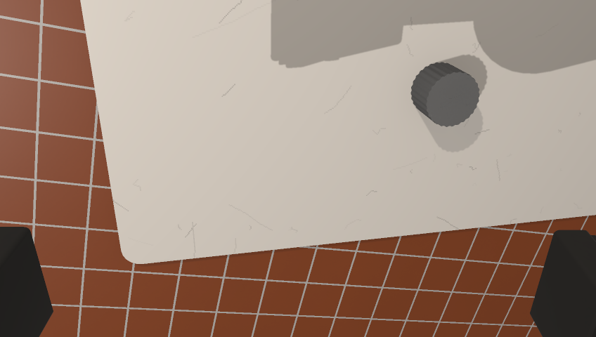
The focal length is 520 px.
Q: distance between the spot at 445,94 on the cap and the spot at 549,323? ~13.1 centimetres
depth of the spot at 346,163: The camera is 24.1 centimetres from the spot at 346,163.
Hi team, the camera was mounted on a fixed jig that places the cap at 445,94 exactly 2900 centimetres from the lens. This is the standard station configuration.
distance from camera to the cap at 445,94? About 21.7 centimetres, going by the photo. Is 2900 centimetres a typo?
